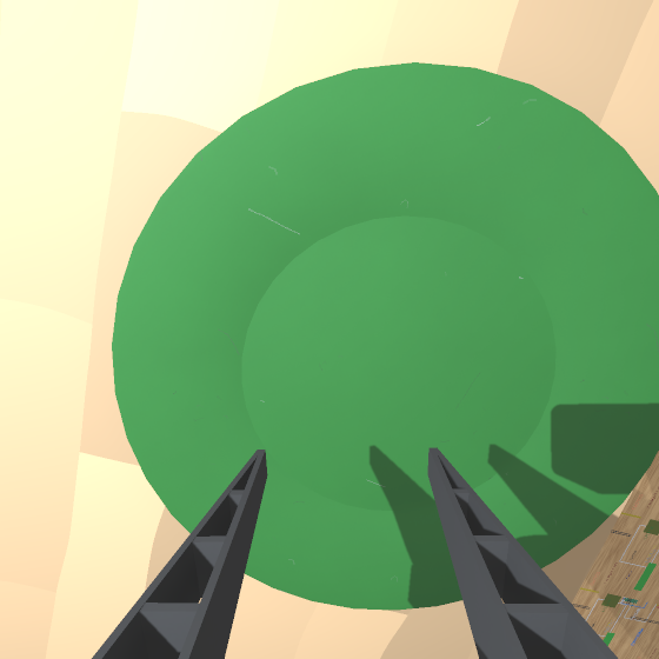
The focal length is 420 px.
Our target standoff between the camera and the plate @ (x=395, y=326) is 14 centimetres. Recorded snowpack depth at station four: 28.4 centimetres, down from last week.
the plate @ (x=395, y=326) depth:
20 centimetres
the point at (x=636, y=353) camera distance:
19.7 centimetres
